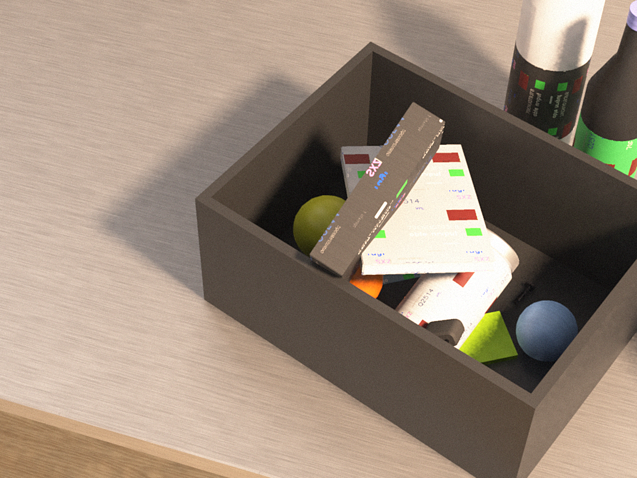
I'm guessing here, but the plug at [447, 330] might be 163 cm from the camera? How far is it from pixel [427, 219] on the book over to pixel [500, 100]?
It comes to 38 cm.
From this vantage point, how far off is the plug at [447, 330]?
I'd say 126 cm.
